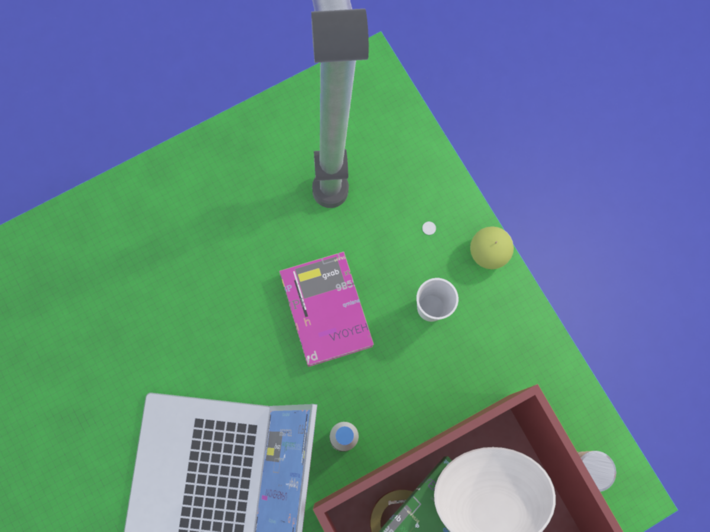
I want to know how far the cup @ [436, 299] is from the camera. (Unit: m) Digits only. 1.65
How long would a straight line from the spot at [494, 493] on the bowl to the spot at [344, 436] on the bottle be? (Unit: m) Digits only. 0.26
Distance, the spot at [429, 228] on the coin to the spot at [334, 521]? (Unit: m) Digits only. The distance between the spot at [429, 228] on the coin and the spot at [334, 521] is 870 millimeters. 0.87
